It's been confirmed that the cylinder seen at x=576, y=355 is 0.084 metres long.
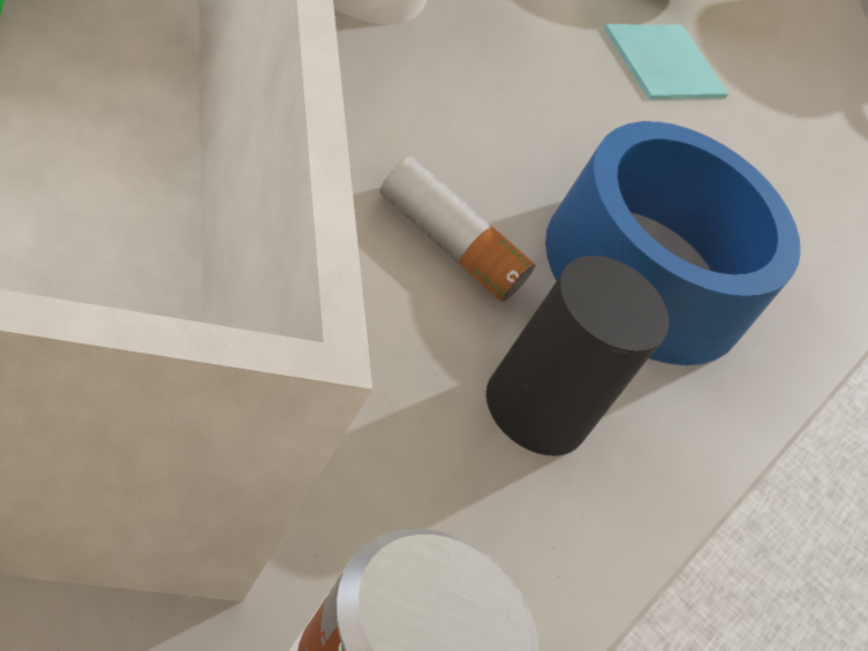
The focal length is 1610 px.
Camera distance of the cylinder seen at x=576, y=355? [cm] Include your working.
Physical size = 8.4 cm (given)
Opposite edges: (512, 439), (637, 272)
Apparent size = sqrt((637 - 512)^2 + (439 - 272)^2) = 209 px
Depth = focal length * physical size / apparent size = 1610 * 8.4 / 209 = 64.7 cm
